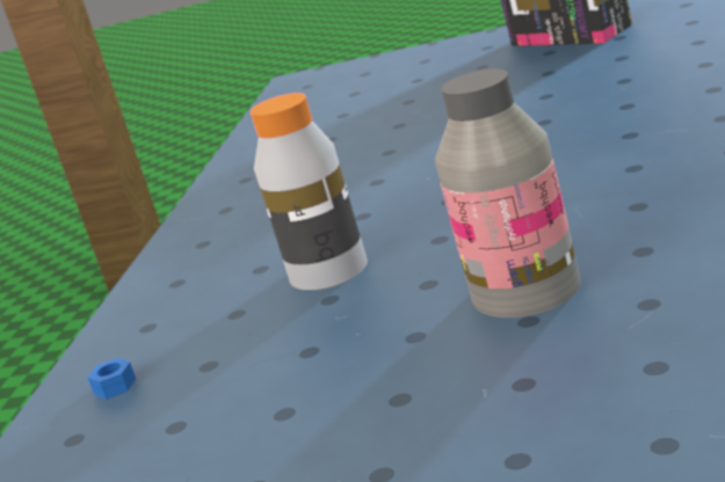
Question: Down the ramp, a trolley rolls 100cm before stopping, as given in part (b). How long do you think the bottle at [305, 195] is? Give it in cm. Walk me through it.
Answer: Depth ≈ 61.5 cm
Opposite edges: (276, 98), (332, 285)
Apparent size = √((332 − 276)² + (285 − 98)²) = 195 px
Focal length ≈ 1180 px
True size = depth × apparent size / focal length = 61.5 × 195 / 1180 = 10.2 cm
